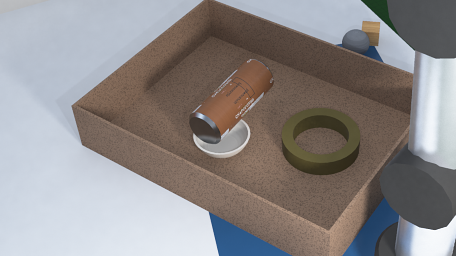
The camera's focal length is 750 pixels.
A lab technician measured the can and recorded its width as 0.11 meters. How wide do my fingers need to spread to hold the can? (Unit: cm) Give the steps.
Actual size ≈ 11.0 cm, as given
So the width is 11.0 cm.
